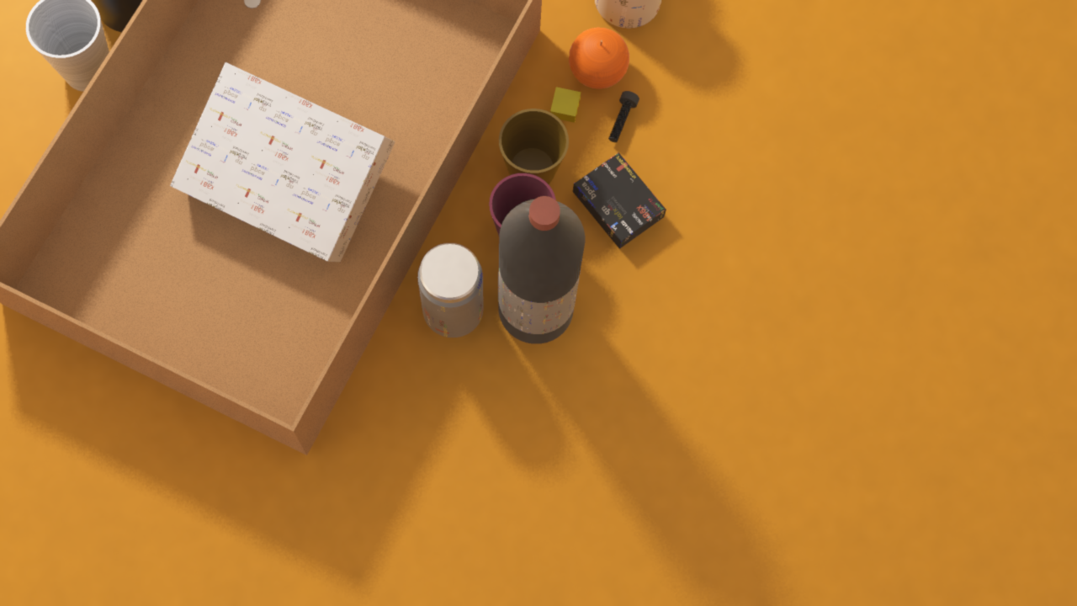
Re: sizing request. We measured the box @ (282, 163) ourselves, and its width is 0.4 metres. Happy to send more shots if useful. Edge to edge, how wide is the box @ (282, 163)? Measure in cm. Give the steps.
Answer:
Actual span = 40.0 cm (from the question)
So the width is 40.0 cm.
